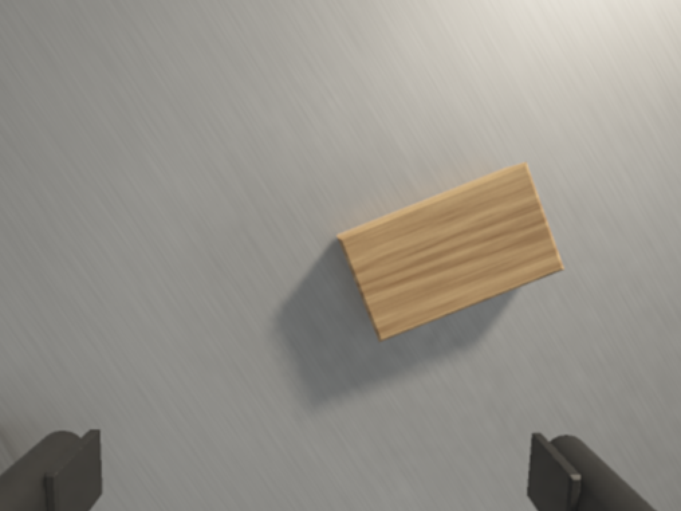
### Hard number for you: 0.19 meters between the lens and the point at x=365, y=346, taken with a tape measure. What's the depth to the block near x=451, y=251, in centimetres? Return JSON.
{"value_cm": 16.4}

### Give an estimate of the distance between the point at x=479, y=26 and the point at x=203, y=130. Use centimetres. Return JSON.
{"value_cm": 11.6}

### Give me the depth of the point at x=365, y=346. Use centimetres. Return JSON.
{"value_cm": 19}

